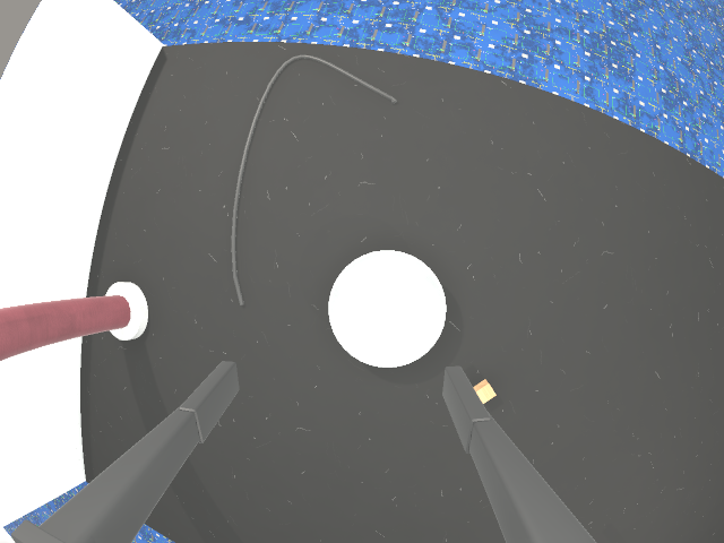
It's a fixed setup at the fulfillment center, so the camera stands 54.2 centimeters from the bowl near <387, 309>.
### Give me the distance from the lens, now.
54.2 centimeters

